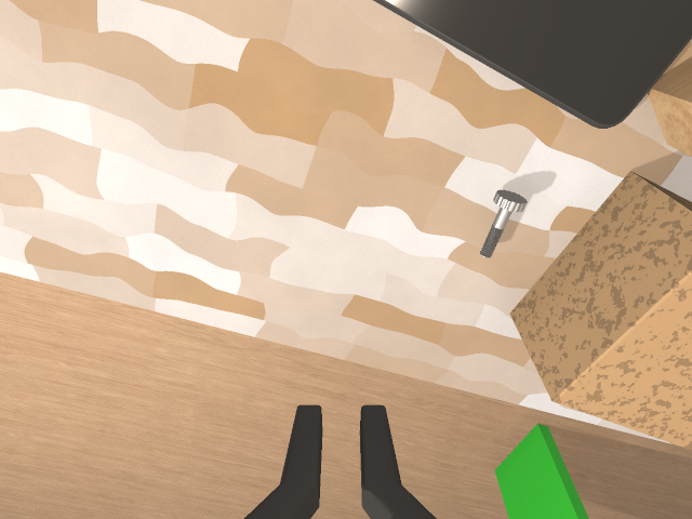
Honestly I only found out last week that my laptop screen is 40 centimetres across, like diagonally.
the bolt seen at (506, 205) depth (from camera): 20 centimetres
